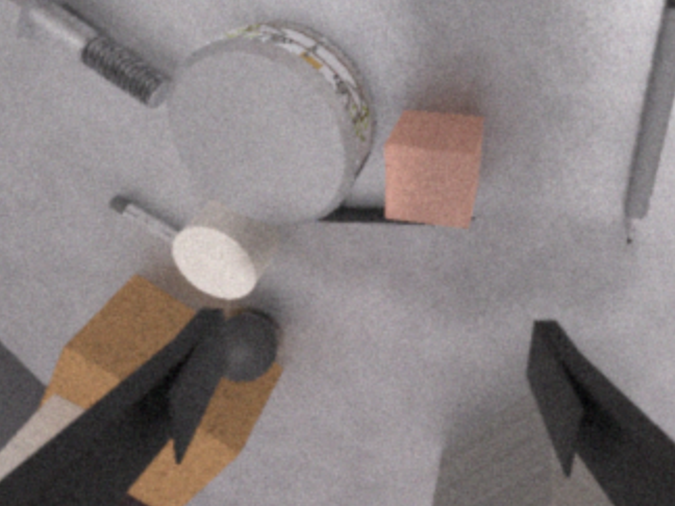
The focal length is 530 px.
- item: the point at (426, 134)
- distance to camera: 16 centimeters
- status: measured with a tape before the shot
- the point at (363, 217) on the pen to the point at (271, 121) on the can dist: 5.6 centimeters
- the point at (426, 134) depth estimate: 16 centimeters
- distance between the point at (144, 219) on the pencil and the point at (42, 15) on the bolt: 9 centimeters
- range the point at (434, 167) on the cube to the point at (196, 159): 8.1 centimeters
